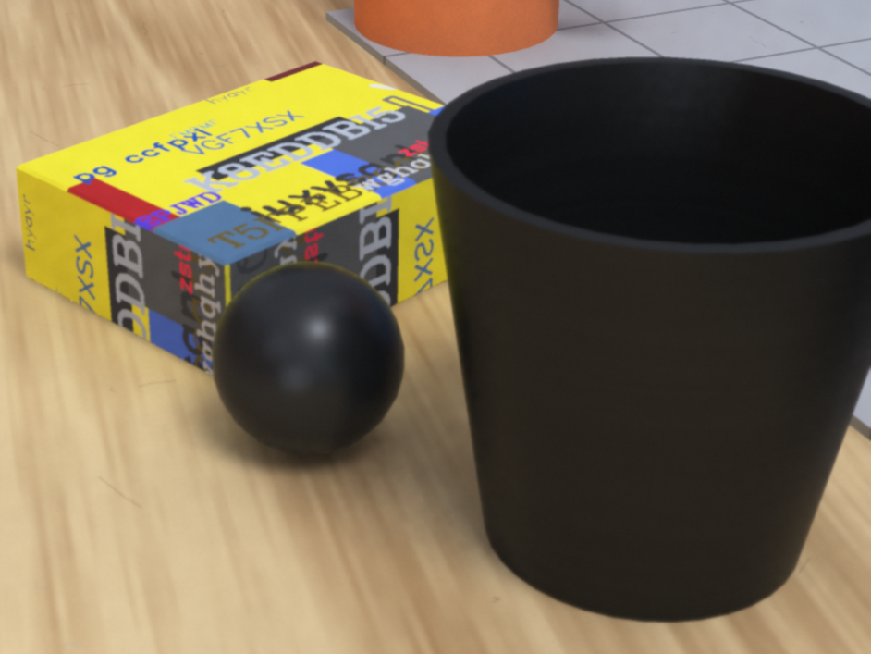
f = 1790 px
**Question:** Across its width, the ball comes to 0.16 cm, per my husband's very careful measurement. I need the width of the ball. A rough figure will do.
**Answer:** I think there's been a mix-up: it looks like 4 cm, not 0.16 cm.

